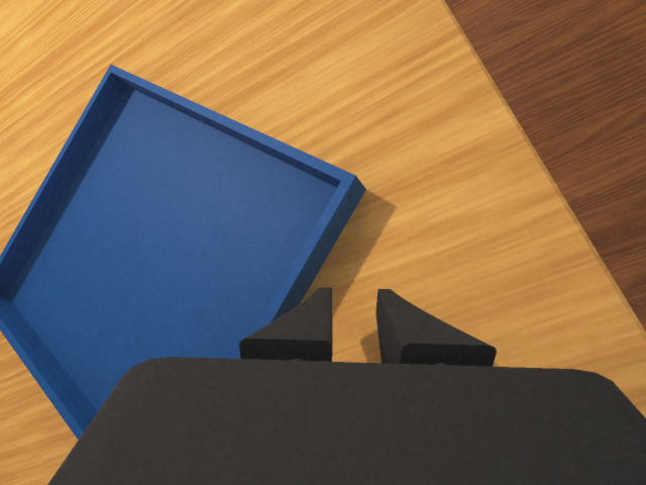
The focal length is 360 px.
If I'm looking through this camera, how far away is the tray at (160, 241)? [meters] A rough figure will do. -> 0.2 m
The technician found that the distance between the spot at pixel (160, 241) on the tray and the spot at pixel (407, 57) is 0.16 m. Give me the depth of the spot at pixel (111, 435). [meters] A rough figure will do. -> 0.07 m
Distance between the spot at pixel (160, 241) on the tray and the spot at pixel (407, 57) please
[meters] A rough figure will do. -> 0.16 m
